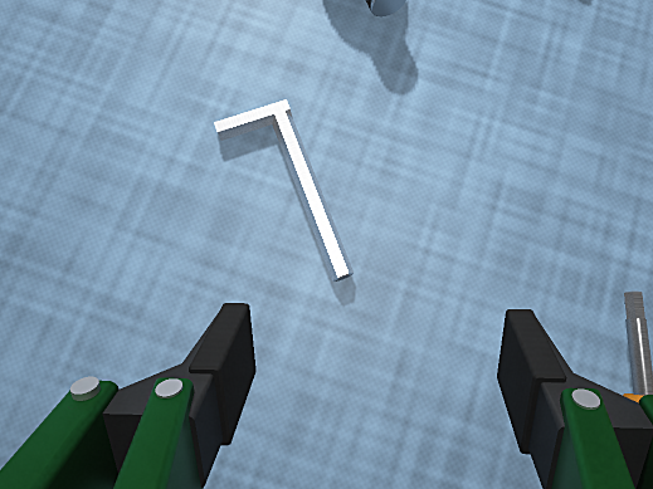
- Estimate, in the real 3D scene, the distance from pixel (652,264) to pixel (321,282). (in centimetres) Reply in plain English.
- The Euclidean distance from pixel (652,264) to pixel (321,282) measures 13 centimeters.
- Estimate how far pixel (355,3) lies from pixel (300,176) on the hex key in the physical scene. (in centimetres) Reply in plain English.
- As the crow flies, pixel (300,176) on the hex key to pixel (355,3) is 9 centimeters.
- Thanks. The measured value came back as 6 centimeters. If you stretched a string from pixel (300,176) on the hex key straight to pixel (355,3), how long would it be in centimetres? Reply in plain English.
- From pixel (300,176) on the hex key to pixel (355,3) it is 6 centimeters.
